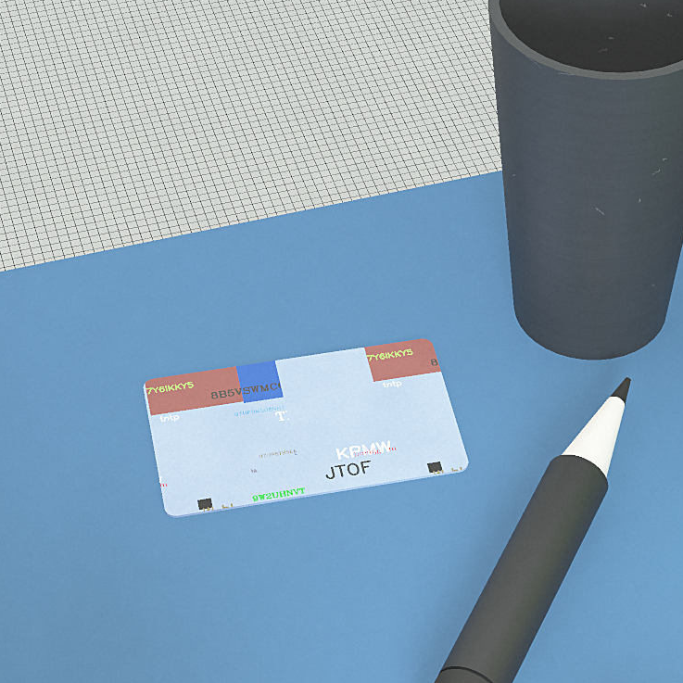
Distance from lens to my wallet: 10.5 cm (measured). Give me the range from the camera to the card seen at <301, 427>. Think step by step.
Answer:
Actual span ≈ 8.6 cm
Edge pixels: (154, 449), (449, 402)
Span in pixels = √((449 - 154)² + (449 - 402)²) = 299 px
Focal length ≈ 2280 px
Distance = focal length · actual span / span in pixels = 2280 · 8.6 / 299 = 65.6 cm
